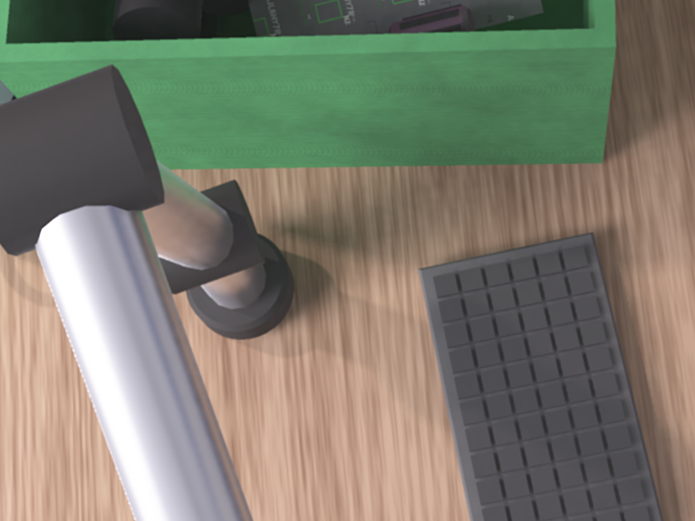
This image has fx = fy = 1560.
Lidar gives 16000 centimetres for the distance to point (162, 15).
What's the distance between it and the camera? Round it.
It looks closer to 105 centimetres, so I'd double-check that 16000 centimetres.

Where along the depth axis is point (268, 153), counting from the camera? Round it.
116 centimetres

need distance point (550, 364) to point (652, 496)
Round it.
11 centimetres

